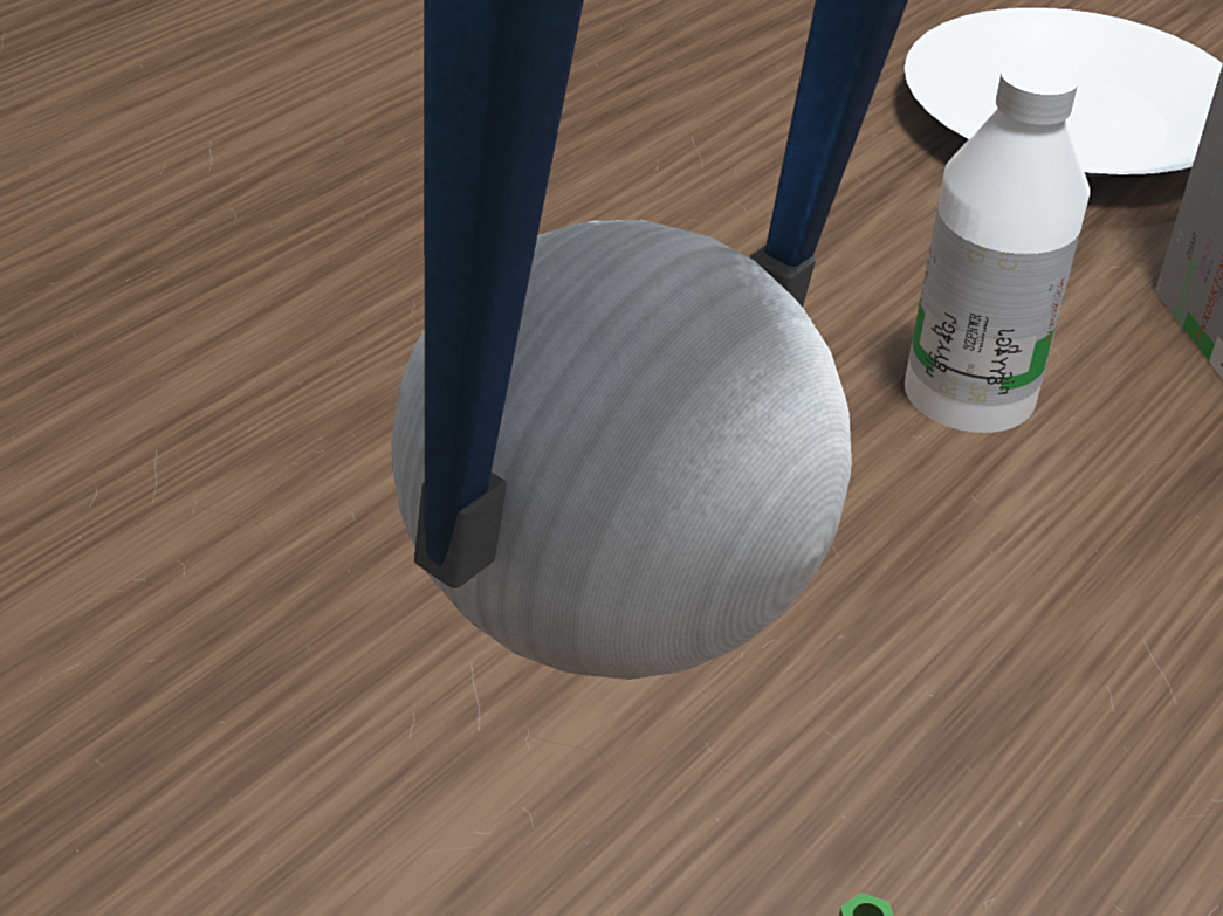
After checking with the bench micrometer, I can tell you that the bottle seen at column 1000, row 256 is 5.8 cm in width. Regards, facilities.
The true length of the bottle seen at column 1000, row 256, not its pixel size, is 16.2 cm.
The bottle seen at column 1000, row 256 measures 5.8 cm across.
